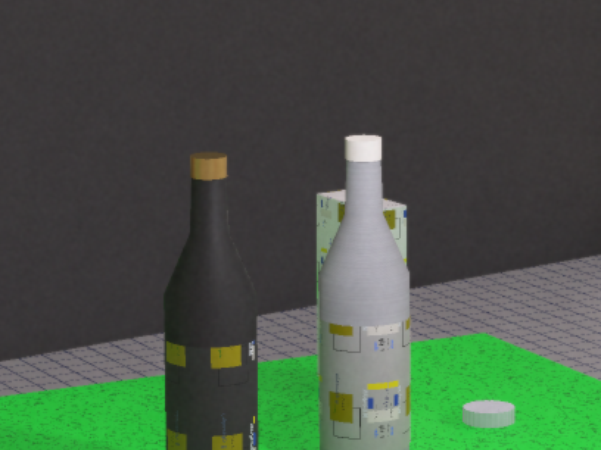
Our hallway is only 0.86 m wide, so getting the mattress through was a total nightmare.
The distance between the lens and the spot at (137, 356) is 6.92 m.
